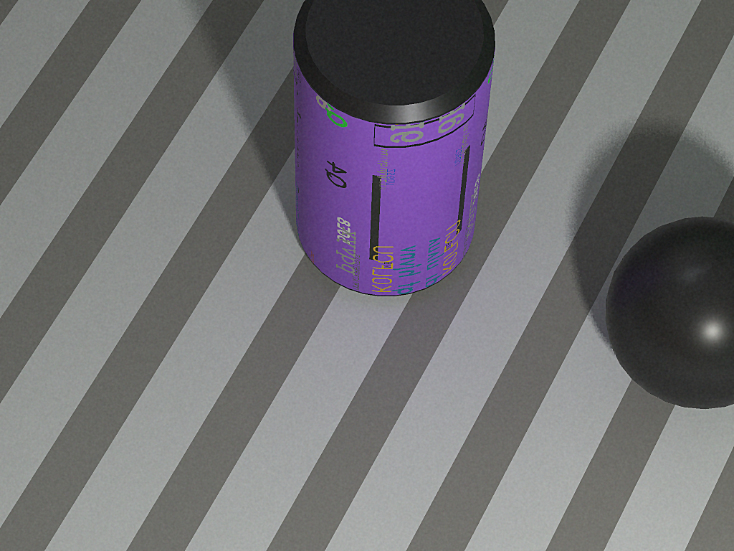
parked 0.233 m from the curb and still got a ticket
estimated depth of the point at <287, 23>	0.899 m.
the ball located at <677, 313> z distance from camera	0.77 m.
